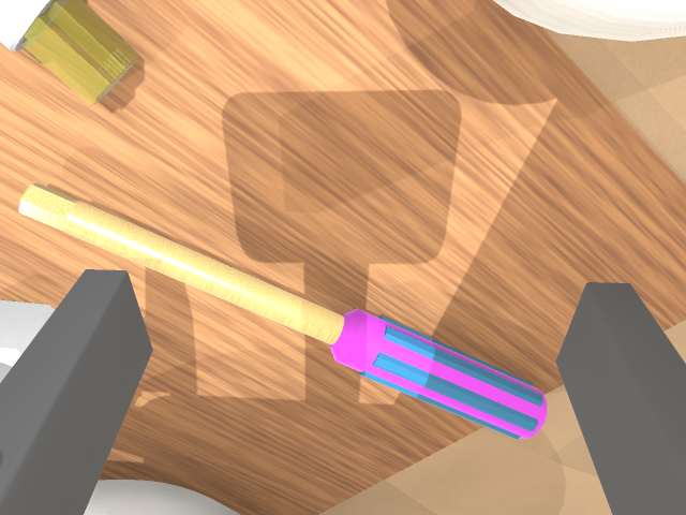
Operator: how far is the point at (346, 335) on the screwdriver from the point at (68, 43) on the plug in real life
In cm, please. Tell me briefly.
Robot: About 8.4 cm.
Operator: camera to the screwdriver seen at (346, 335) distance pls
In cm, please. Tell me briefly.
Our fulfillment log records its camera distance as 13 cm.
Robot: Depth: 13 cm.
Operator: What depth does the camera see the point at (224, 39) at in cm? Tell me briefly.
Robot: 10 cm.
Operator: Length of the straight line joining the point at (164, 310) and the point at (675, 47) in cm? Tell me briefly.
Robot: Straight line: 13.3 cm.
